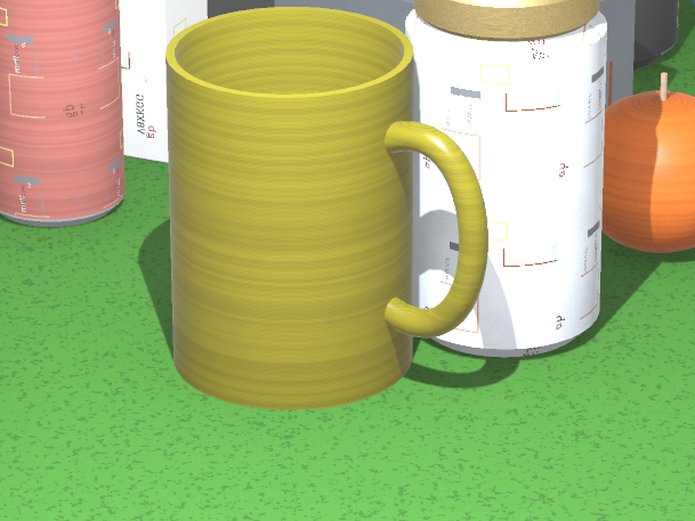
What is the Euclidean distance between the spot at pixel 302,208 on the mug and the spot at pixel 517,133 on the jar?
Approx. 0.08 m
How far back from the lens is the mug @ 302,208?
Approx. 1.22 m
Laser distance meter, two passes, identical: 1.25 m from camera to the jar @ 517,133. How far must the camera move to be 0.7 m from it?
0.55 m
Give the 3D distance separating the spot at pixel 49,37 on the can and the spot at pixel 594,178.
Approx. 0.22 m
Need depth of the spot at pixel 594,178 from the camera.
Approx. 1.28 m
